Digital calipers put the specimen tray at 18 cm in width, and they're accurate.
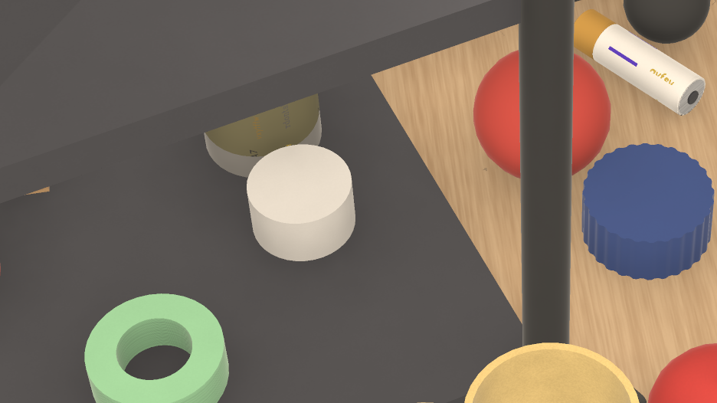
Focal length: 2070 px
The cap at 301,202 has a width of 4.5 cm.
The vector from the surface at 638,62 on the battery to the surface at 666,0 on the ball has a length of 3.3 cm.
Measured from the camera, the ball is 99.7 cm away.
